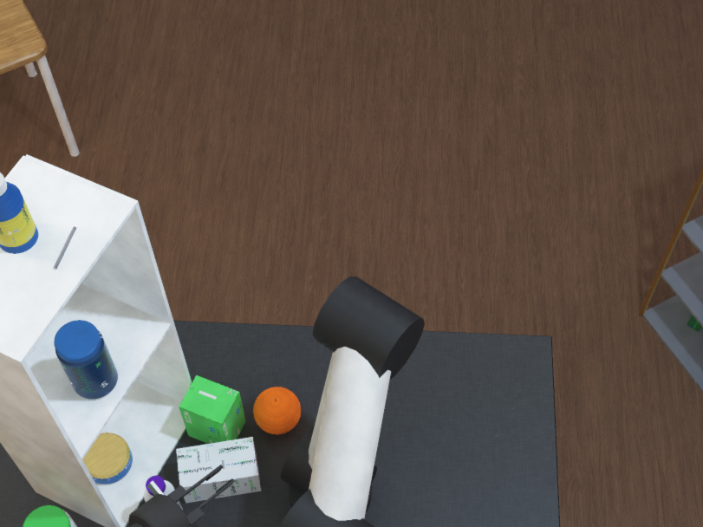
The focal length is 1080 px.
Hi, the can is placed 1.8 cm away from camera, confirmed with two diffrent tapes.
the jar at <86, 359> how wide Just about 0.07 metres.
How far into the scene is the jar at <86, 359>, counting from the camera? I'd say 1.49 metres.
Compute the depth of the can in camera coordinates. It looks closer to 1.84 metres, so I'd double-check that 1.8 cm.
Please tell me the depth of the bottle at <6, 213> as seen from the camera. 1.29 metres, roughly.
